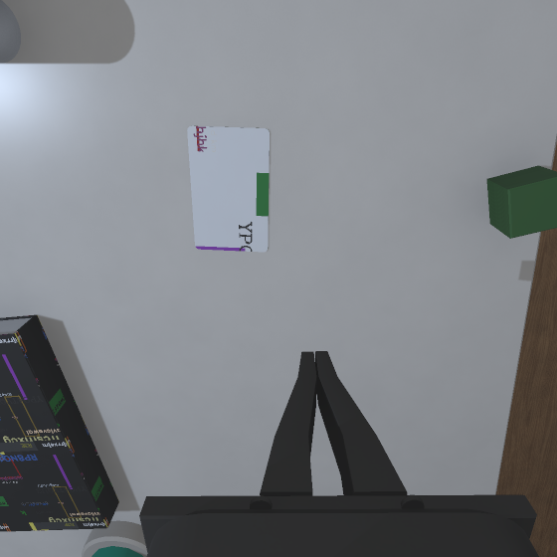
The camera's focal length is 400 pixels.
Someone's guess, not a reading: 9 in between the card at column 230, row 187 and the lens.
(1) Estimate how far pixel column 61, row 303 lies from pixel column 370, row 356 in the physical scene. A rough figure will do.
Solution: 10 in
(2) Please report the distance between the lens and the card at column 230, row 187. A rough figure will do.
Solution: 11 in
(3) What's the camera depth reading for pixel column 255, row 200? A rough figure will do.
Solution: 11 in
